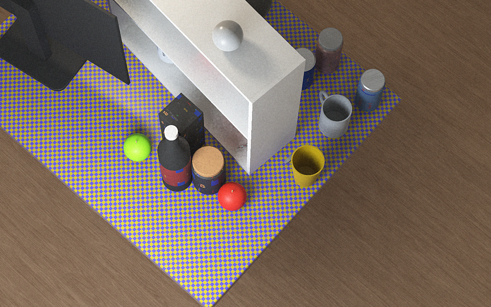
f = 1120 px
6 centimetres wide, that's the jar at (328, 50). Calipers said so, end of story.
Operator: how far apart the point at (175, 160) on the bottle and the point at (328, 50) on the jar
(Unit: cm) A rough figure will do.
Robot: 47 centimetres
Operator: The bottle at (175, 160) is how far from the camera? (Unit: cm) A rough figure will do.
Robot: 248 centimetres
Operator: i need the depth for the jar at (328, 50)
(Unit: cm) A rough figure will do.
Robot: 265 centimetres
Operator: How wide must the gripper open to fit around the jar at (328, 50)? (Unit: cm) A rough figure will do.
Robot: 6 centimetres
